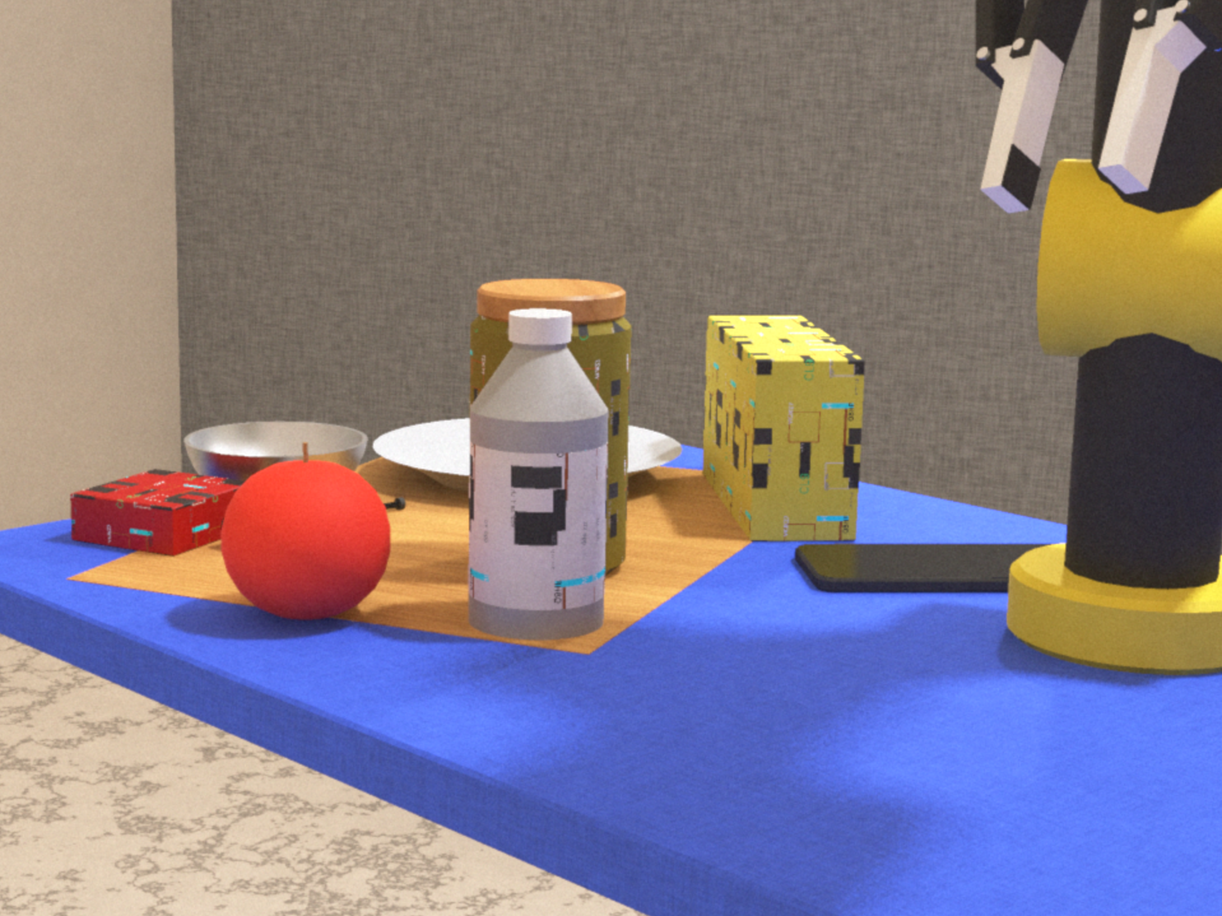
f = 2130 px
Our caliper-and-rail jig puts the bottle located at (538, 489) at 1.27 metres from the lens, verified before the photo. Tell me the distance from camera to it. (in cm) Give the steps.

Depth = 127.0 cm (your figure)
No estimate is needed, so the answer is 127.0 cm.
